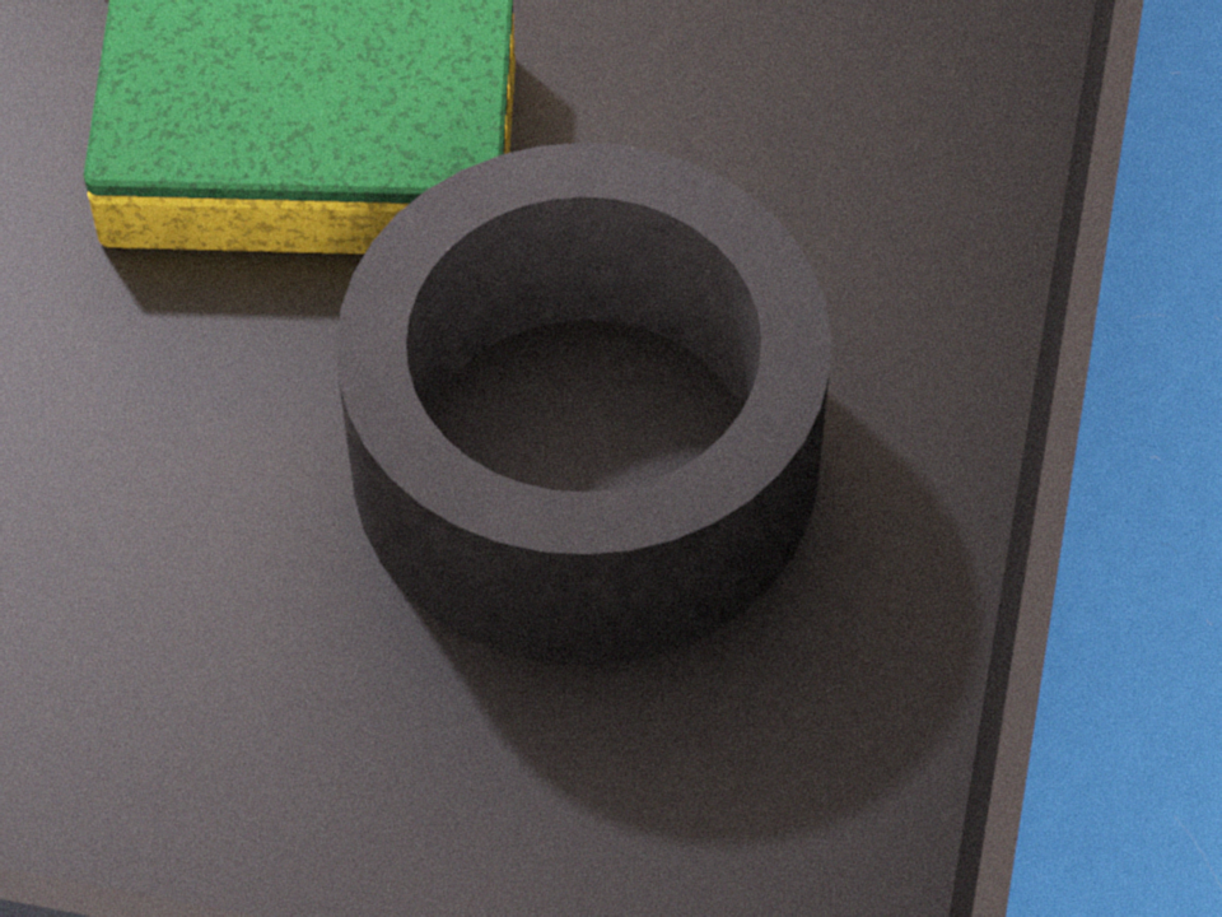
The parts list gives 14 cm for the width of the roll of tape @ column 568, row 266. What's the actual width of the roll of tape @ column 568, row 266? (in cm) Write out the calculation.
Real span ≈ 14.0 cm (your figure)
So the width is 14.0 cm.
